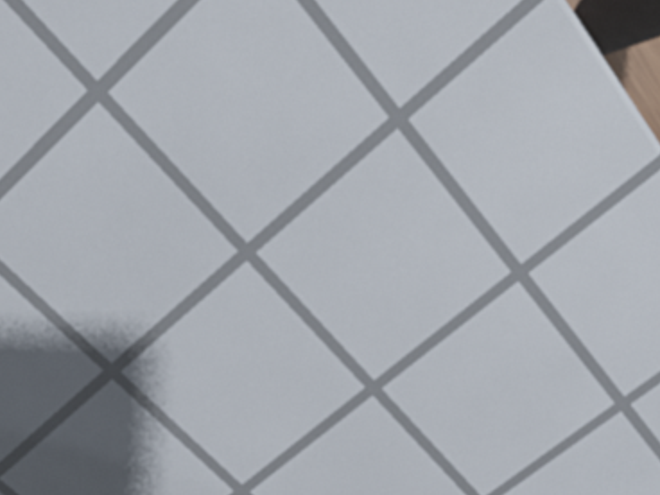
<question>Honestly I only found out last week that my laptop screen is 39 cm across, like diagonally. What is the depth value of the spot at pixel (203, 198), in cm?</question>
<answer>11.8 cm</answer>
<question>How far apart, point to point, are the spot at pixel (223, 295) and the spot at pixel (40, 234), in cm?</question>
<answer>3.9 cm</answer>
